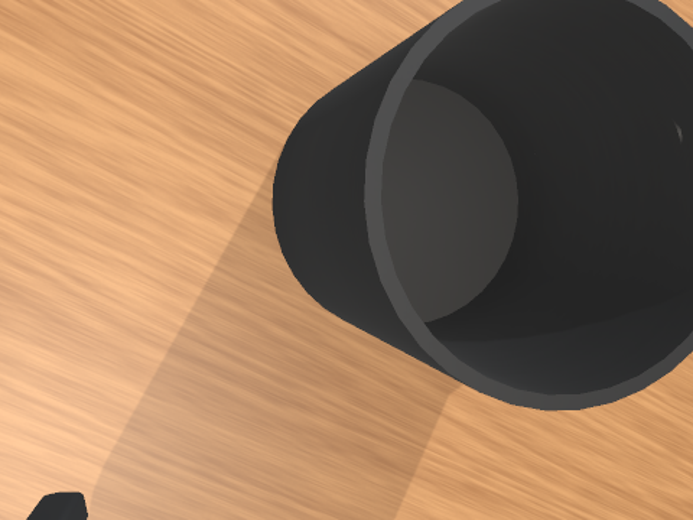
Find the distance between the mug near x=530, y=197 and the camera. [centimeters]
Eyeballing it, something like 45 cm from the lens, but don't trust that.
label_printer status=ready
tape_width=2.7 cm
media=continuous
24
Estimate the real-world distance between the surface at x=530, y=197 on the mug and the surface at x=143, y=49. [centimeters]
12.1
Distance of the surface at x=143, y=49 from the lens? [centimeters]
22.2
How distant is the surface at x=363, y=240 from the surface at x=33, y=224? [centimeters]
11.9
